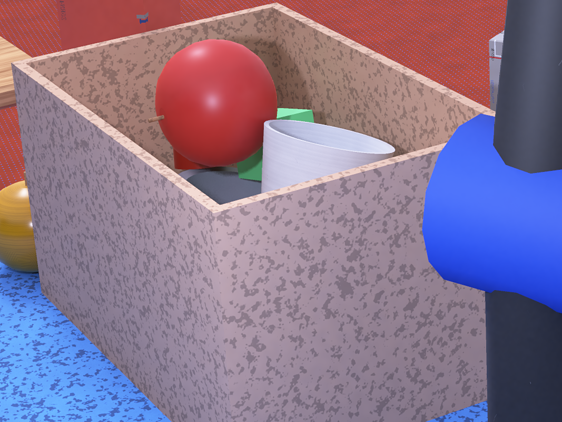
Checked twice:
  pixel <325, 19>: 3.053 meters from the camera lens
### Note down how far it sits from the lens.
3.053 meters

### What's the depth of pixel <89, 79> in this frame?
0.956 meters

